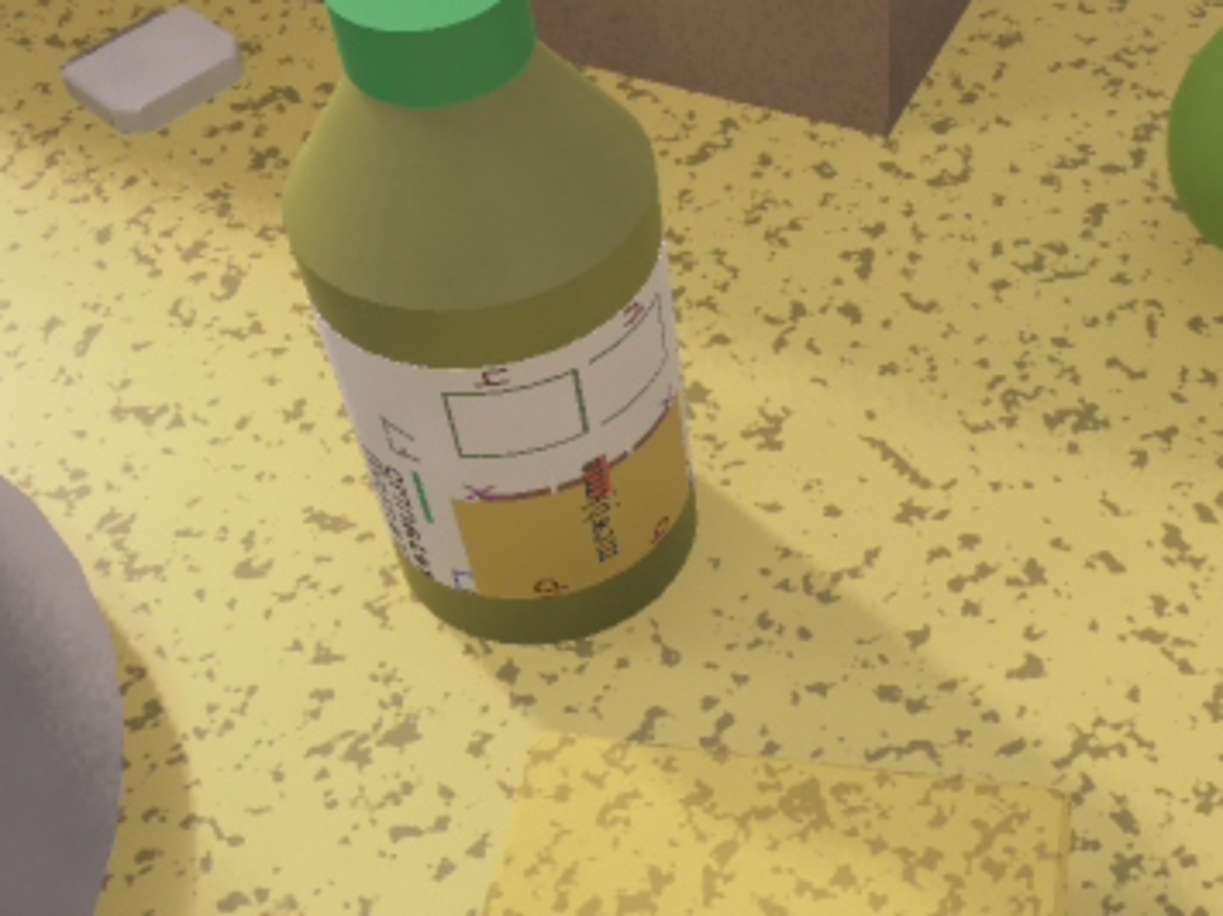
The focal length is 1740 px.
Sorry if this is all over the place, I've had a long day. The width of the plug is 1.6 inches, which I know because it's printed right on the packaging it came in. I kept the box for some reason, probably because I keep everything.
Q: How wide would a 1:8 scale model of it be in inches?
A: 0.2 inches
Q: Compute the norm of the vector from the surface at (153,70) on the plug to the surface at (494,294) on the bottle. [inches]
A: Around 9.1 inches
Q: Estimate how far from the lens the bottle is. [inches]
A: Around 10.9 inches
